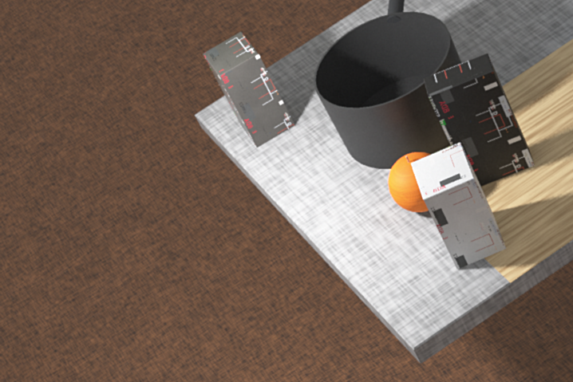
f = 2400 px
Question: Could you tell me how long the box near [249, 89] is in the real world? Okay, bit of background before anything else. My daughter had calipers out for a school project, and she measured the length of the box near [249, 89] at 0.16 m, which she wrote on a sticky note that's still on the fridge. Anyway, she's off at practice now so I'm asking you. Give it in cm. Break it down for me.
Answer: True size = 16.0 cm (given)
There's nothing to calculate: the length is 16.0 cm.
